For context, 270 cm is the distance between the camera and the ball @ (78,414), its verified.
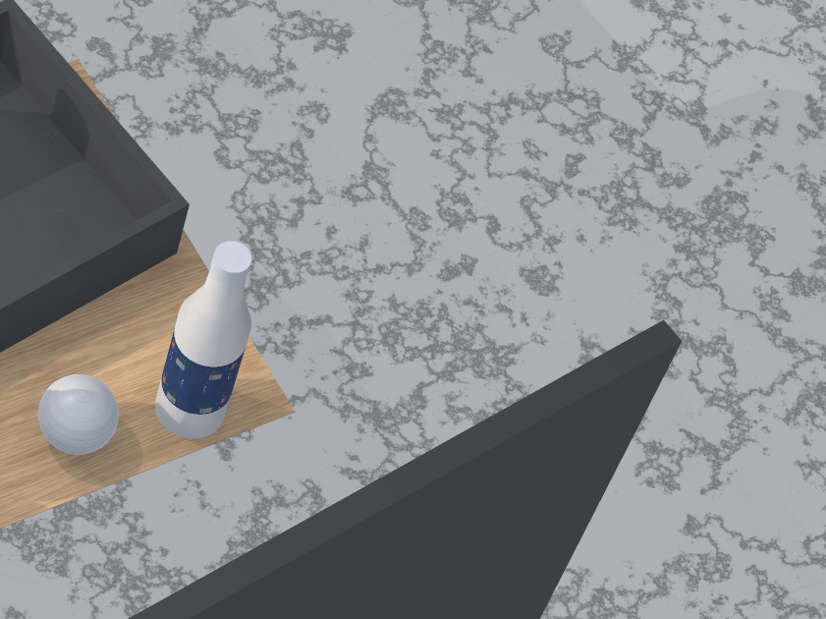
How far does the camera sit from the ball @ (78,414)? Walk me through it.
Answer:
Distance from the camera ≈ 270.0 cm (given)
No estimate is needed, so the answer is 270.0 cm.
